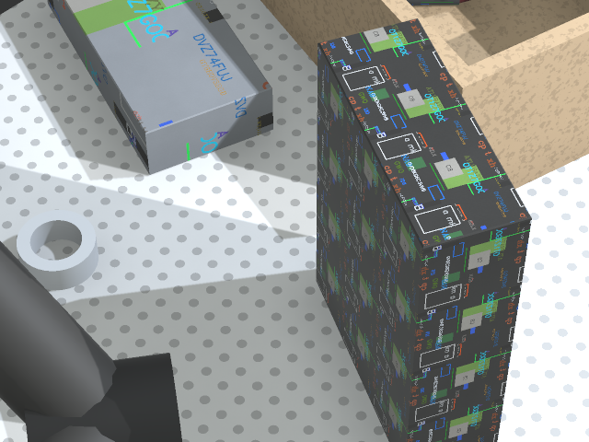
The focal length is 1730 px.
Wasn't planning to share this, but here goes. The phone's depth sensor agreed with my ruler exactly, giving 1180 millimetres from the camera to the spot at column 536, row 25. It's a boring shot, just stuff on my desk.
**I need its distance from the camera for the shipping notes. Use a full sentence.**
The camera sees the spot at column 536, row 25 at a depth of 1180 millimetres.

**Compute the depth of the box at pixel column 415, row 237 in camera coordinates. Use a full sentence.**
The camera depth at the box at pixel column 415, row 237 is 809 millimetres.

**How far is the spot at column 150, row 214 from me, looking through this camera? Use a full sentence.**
The distance between the lens and the spot at column 150, row 214 is 1078 millimetres.

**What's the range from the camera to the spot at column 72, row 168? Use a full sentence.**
The range from the camera to the spot at column 72, row 168 is 1103 millimetres.

